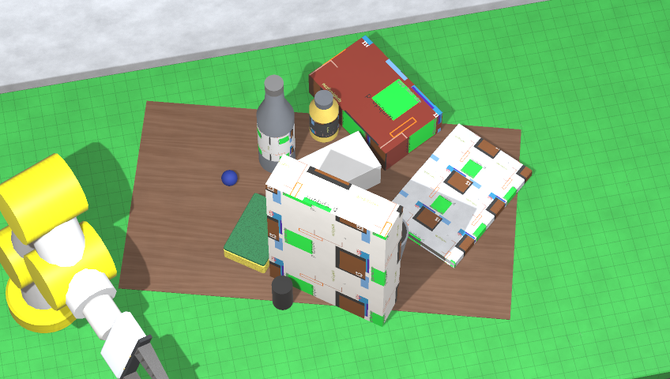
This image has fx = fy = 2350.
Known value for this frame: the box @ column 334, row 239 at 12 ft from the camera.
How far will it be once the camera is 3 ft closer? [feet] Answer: 9 ft.
